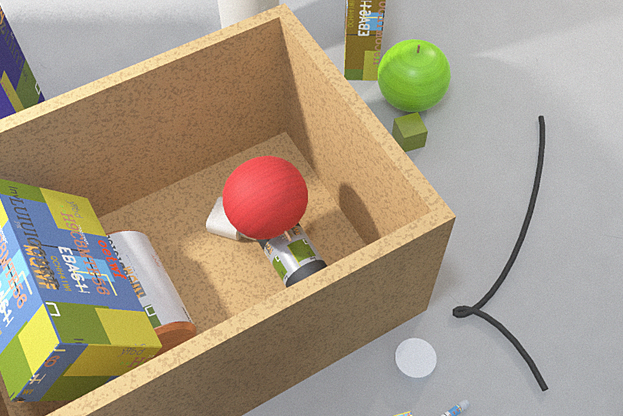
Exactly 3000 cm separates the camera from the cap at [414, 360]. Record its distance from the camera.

Roughly 65.2 cm. The 3000 cm figure must have the wrong number or unit.

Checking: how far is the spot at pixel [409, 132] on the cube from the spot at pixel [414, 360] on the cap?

around 24.1 cm

